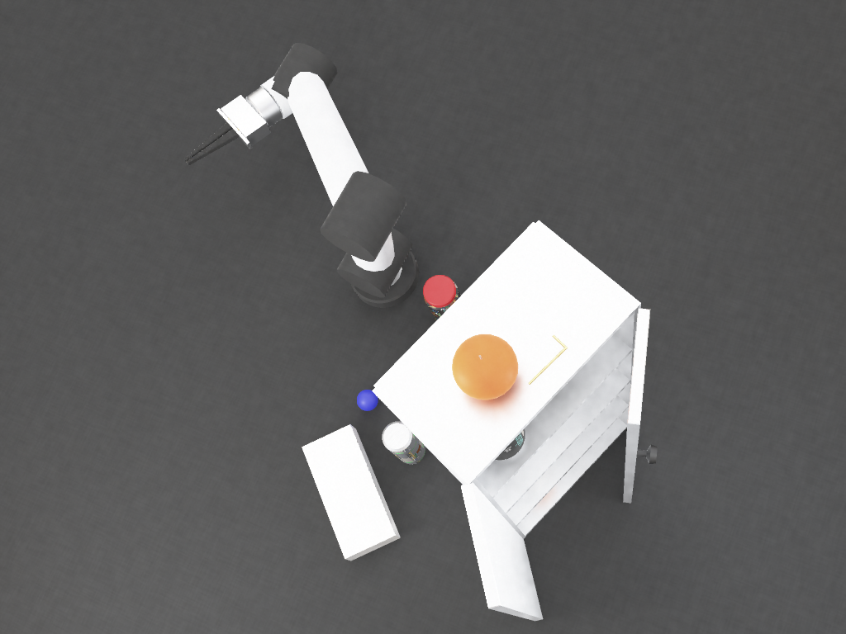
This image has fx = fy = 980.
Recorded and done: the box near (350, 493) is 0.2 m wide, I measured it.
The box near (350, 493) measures 0.2 m across.
